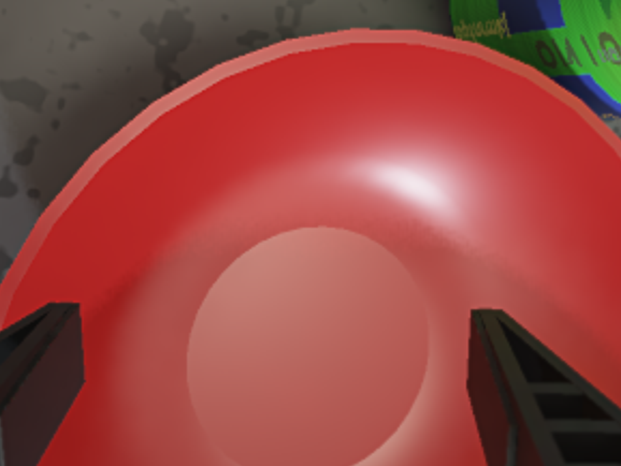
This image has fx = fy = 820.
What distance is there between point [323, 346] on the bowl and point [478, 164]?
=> 7 cm
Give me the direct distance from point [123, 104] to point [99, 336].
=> 6.2 cm
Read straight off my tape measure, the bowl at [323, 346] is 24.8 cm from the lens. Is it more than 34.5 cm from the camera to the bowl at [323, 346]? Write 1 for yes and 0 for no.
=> 0
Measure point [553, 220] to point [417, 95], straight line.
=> 5.7 cm
